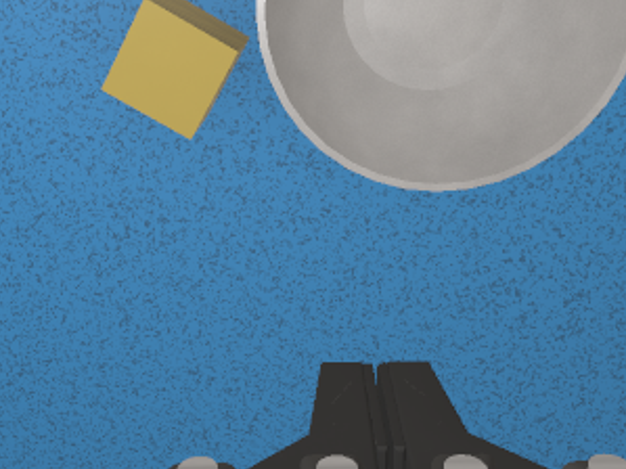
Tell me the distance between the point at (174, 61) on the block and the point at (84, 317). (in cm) 14.8 centimetres
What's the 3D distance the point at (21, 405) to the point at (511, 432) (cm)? 24.8 centimetres
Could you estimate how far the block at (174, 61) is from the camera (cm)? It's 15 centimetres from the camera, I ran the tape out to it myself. 15 centimetres
